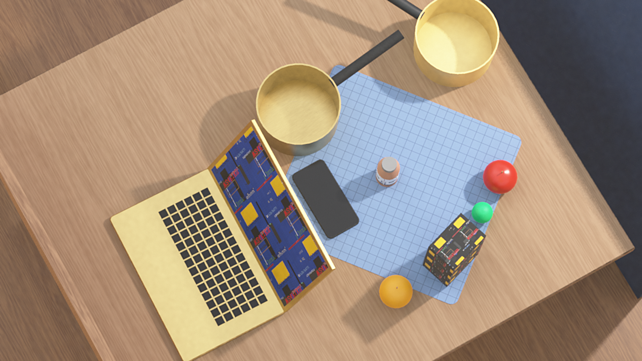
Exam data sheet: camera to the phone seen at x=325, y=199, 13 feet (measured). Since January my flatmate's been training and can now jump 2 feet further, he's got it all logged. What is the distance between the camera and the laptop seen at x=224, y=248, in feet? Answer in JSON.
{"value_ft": 12.9}
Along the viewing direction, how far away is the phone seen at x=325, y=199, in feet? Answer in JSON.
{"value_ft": 13}
